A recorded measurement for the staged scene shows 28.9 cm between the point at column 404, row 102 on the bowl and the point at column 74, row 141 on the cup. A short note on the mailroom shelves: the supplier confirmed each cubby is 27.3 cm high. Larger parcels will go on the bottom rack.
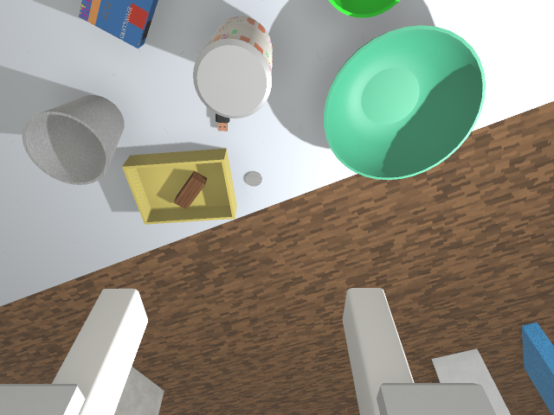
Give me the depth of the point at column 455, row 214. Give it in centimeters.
100.3
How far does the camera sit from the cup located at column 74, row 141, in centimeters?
30.3
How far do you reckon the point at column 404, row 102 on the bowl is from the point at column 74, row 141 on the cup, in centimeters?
28.9
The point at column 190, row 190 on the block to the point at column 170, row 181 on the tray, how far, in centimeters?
2.6
